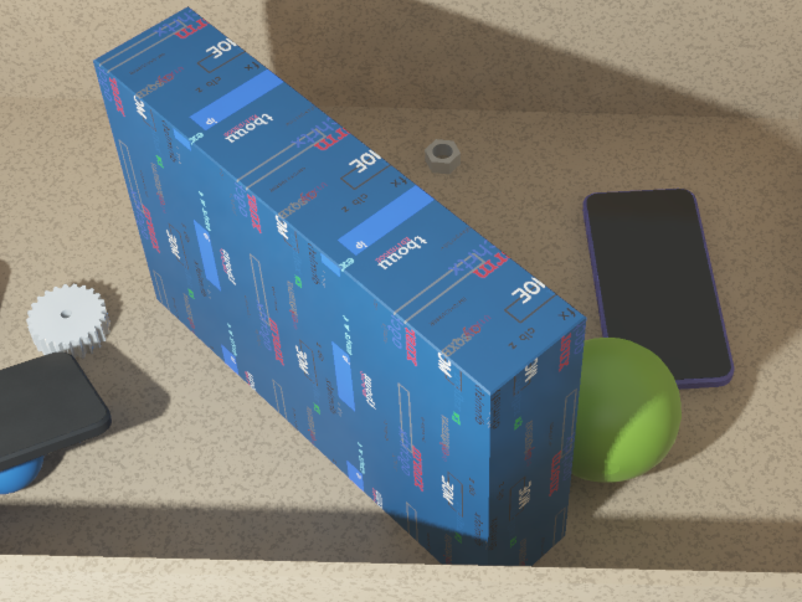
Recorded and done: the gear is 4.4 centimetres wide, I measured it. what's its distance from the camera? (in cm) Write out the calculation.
Actual size = 4.4 cm (given)
Edge pixels: (26, 321), (108, 321)
Size in pixels = 108 - 26 = 82 px
Focal length ≈ 1490 px
Distance from the camera = focal length · actual size / size in pixels = 1490 · 4.4 / 82 = 80.0 cm
